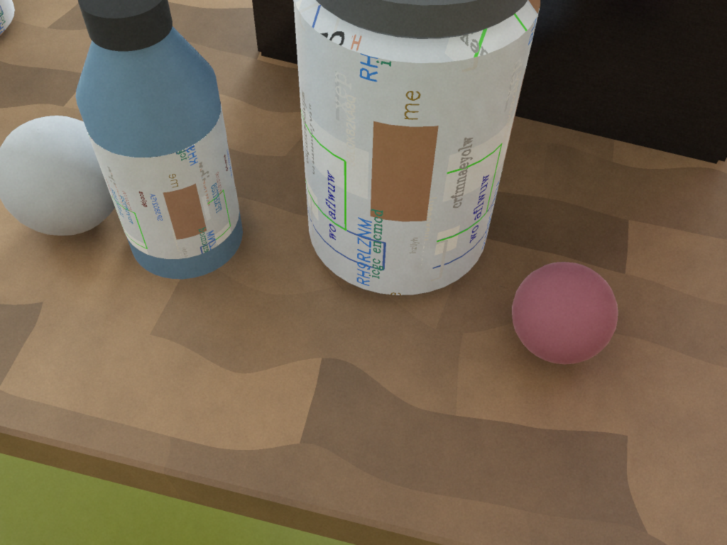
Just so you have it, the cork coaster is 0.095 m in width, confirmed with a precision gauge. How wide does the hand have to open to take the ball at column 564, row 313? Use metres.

0.041

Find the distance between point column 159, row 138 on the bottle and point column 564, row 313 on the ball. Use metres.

0.169

